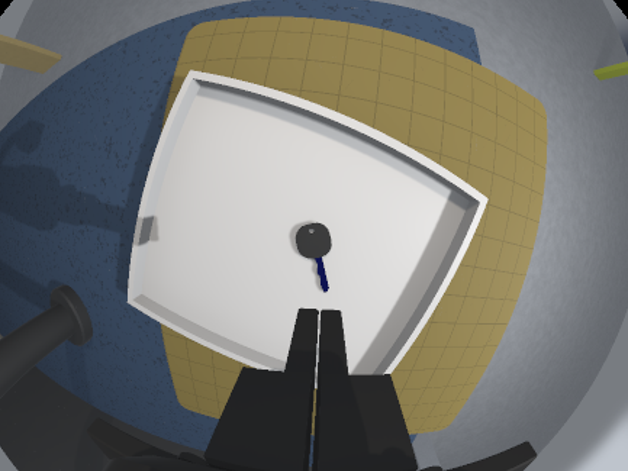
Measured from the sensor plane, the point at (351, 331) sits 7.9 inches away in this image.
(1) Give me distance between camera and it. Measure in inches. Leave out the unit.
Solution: 7.9
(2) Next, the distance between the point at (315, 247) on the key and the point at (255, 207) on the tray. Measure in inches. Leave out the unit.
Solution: 2.1
